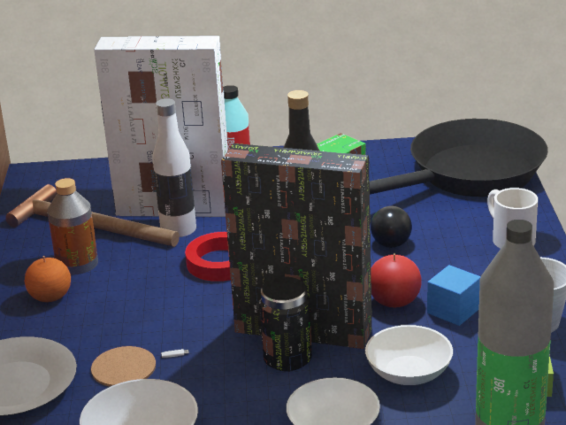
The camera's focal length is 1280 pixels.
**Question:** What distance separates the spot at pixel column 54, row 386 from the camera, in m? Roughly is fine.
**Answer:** 1.8m.

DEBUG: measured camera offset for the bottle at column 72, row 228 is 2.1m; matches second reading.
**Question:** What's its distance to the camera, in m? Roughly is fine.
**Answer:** 2.1m.

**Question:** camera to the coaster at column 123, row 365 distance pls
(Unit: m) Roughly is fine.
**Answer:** 1.9m.

